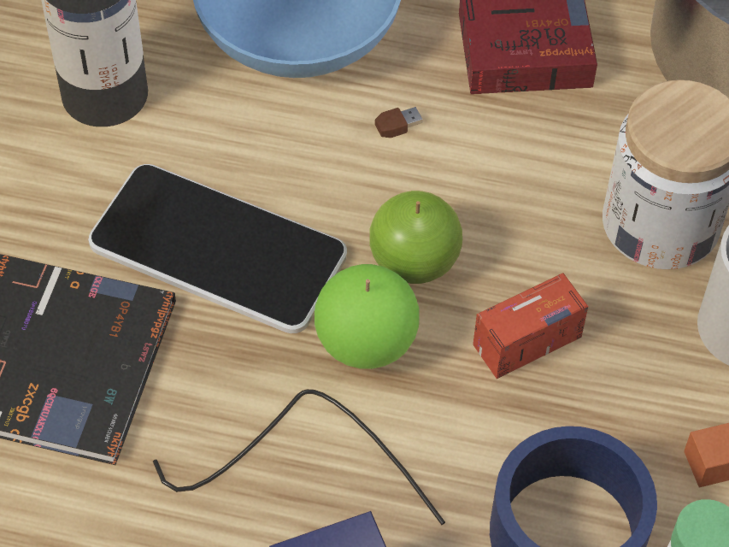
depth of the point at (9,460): 1081 mm
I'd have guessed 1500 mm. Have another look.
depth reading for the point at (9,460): 1081 mm
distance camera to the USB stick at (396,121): 1216 mm
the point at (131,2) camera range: 1149 mm
